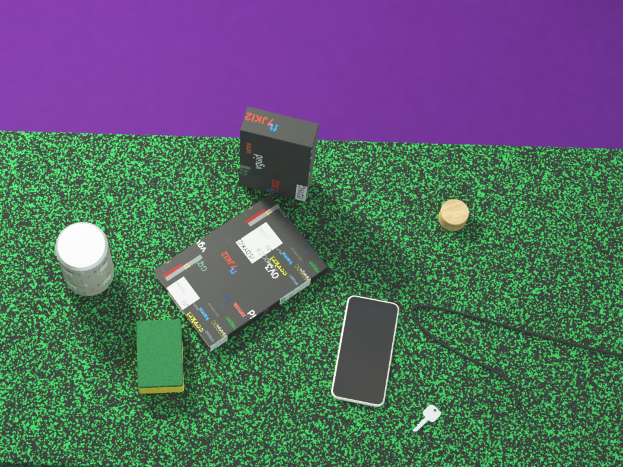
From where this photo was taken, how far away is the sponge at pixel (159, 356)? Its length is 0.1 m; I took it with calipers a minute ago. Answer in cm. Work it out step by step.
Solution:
Physical size = 10.0 cm (as stated)
Opposite edges: (158, 320), (161, 392)
Size in pixels = √((161 − 158)² + (392 − 320)²) = 72 px
Focal length ≈ 1260 px
Depth = focal length × physical size ÷ size in pixels = 1260 × 10.0 ÷ 72 = 175.0 cm
